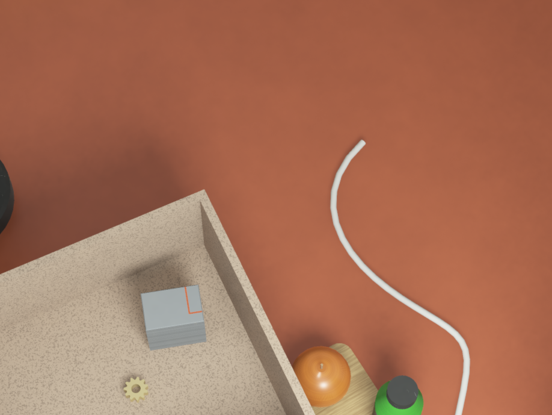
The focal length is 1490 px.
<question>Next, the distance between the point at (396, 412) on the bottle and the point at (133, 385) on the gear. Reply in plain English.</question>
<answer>It's about 0.28 m.</answer>
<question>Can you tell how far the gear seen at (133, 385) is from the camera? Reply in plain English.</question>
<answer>Around 1.54 m.</answer>
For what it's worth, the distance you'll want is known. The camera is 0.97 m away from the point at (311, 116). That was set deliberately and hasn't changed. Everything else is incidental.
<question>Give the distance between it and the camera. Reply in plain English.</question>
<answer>That's 0.97 m.</answer>
